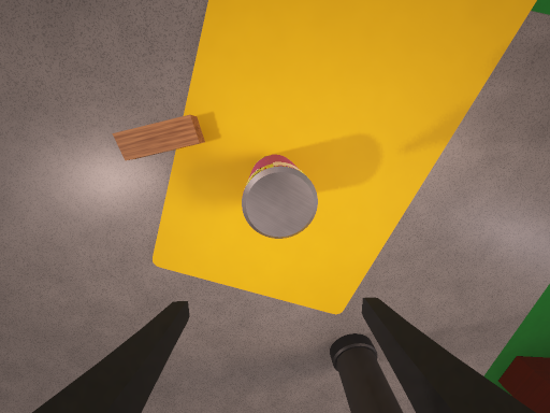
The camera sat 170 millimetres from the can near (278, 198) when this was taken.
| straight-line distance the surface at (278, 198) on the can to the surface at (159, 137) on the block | 178 millimetres |
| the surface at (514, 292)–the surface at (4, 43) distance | 866 millimetres |
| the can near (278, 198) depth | 170 millimetres |
